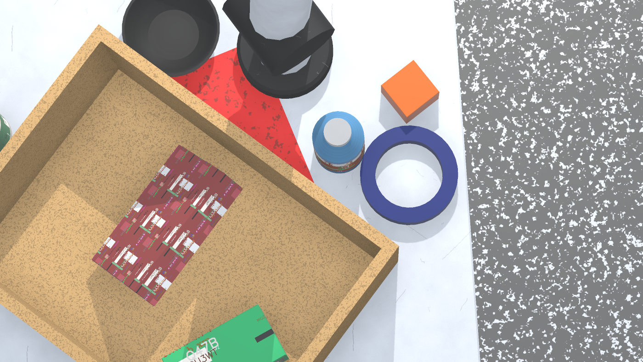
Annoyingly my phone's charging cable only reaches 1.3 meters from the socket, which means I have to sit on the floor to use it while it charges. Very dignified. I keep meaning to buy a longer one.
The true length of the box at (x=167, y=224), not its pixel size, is 0.16 meters.
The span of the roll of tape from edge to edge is 0.11 meters.
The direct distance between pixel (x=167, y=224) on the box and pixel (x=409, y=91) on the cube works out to 0.31 meters.
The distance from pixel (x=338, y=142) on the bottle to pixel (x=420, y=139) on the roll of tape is 0.14 meters.
